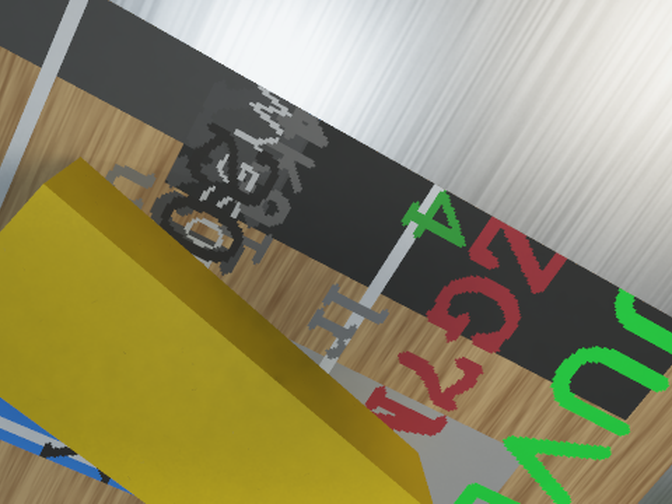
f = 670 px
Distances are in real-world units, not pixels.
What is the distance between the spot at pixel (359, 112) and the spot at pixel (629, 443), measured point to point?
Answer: Straight line: 107 mm.
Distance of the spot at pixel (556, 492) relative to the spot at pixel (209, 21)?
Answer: It's about 141 mm.
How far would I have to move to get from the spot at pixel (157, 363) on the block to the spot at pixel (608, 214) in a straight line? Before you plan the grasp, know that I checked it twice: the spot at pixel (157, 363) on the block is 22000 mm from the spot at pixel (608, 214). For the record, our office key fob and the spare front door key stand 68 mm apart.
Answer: That 22000 mm doesn't fit this picture. I'd estimate 101 mm.
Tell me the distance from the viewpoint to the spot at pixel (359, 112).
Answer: Maybe 138 mm.
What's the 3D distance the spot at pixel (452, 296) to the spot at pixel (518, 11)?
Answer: About 61 mm, straight-line.
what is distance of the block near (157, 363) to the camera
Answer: The depth is 129 mm.
